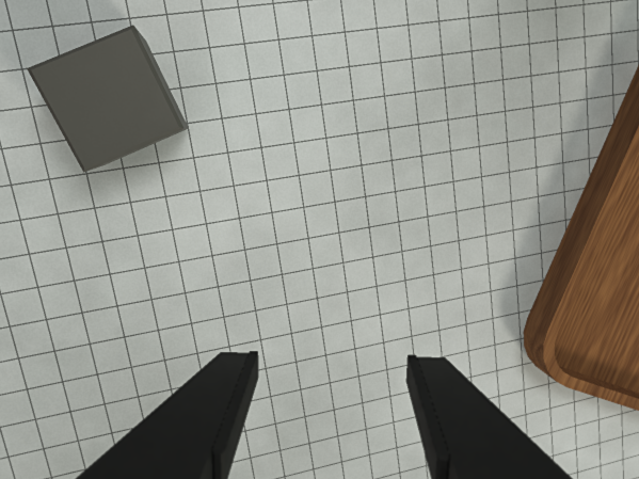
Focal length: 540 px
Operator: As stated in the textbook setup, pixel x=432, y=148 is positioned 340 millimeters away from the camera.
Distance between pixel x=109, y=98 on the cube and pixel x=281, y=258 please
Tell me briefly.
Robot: It comes to 137 millimeters.
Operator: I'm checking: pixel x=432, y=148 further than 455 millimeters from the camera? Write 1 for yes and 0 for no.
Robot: 0
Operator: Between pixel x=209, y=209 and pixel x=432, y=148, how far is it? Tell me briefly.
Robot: It comes to 144 millimeters.
